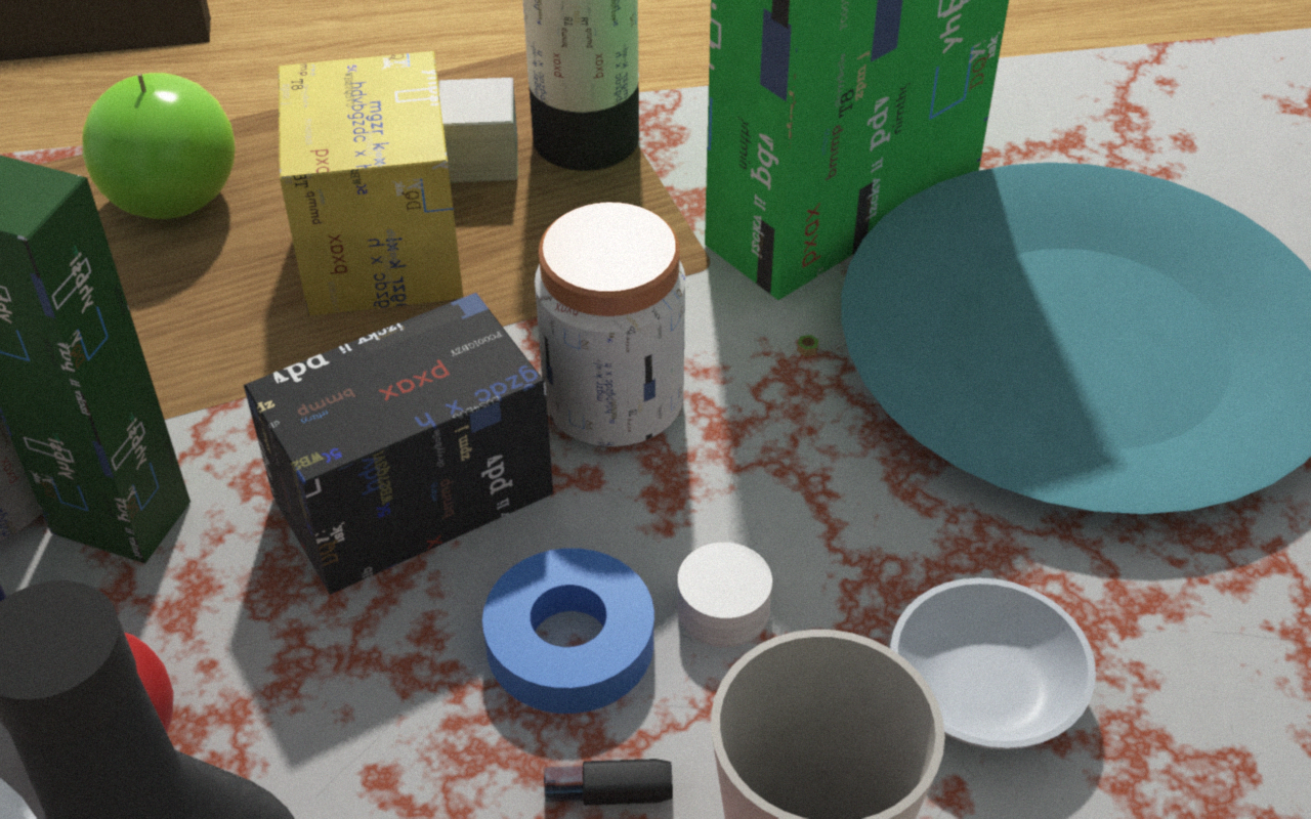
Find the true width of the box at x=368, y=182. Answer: 7.7 cm
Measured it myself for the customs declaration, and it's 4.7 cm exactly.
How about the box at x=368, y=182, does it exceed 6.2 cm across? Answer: No
